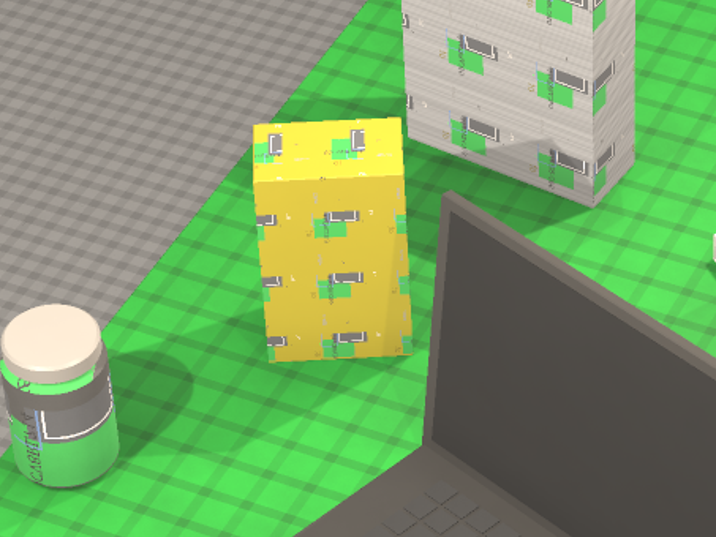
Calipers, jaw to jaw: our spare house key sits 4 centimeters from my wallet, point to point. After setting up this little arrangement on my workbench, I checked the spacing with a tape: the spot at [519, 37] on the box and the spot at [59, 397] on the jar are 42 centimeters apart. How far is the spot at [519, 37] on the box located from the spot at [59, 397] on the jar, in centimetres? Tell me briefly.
I get 42 centimeters.

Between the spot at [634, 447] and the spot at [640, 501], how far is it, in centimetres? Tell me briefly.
I get 4 centimeters.

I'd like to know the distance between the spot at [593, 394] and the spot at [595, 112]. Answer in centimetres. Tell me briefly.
It comes to 33 centimeters.

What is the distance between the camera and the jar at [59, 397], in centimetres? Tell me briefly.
It's 217 centimeters away.

